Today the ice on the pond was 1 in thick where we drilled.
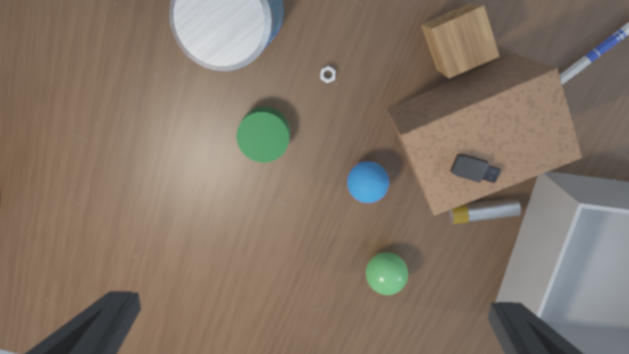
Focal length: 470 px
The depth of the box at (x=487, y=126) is 14.3 in.
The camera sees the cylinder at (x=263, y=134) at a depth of 17 in.
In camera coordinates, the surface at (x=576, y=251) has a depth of 19.5 in.
